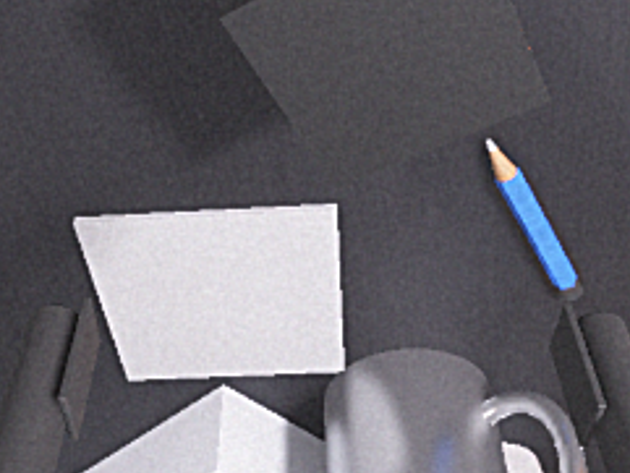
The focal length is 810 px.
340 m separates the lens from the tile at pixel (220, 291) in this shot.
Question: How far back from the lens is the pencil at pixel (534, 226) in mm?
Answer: 312 mm

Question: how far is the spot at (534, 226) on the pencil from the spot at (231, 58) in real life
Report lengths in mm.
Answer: 132 mm

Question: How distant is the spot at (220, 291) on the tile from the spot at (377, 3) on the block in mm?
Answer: 181 mm

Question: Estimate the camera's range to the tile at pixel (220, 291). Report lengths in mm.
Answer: I think there's been a mix-up: it looks like 343 mm, not 340 m.

